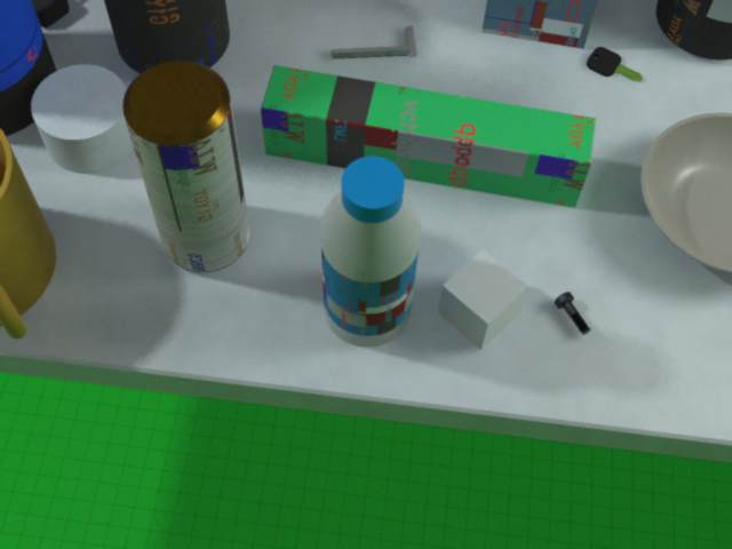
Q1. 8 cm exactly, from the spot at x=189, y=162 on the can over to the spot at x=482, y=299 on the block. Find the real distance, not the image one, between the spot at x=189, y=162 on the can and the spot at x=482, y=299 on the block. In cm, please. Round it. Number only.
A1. 8

